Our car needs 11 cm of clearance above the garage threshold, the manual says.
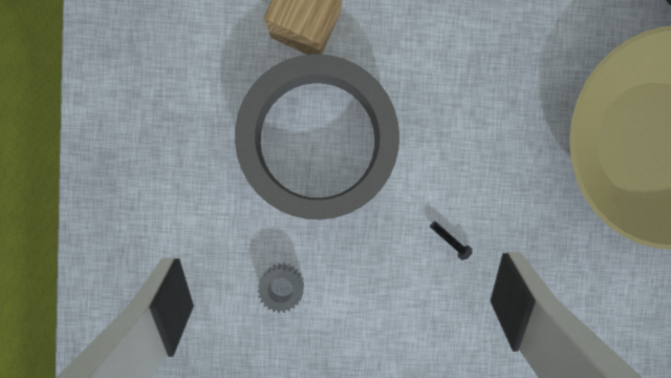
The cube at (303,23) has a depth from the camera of 21.9 cm.
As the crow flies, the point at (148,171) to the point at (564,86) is 28.6 cm.
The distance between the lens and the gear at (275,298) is 25.1 cm.
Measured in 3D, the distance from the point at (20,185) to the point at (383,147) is 107.9 cm.
